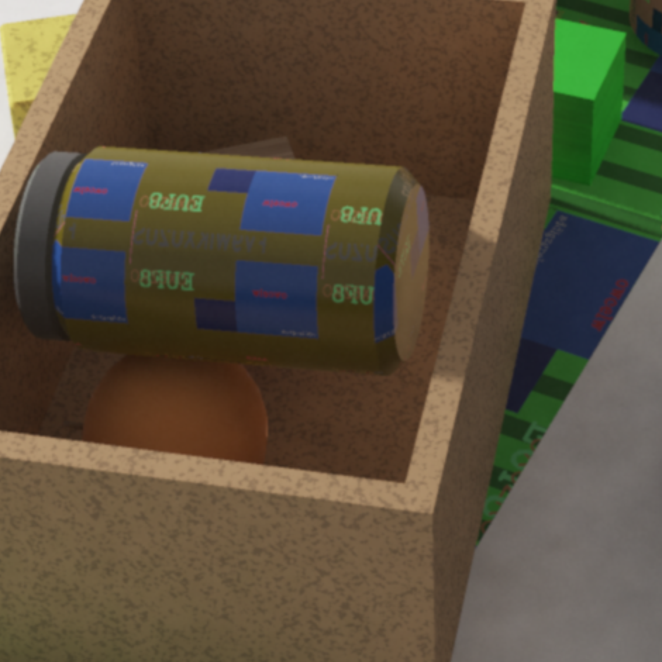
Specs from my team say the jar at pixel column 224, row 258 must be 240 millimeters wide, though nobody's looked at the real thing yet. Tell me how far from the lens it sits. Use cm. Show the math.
True size ≈ 7.7 cm
Opposite edges: (214, 361), (228, 155)
Apparent size = √((228 − 214)² + (361 − 155)²) = 206 px
Focal length ≈ 2400 px
Distance = focal length × true size ÷ apparent size = 2400 × 7.7 ÷ 206 = 89.7 cm
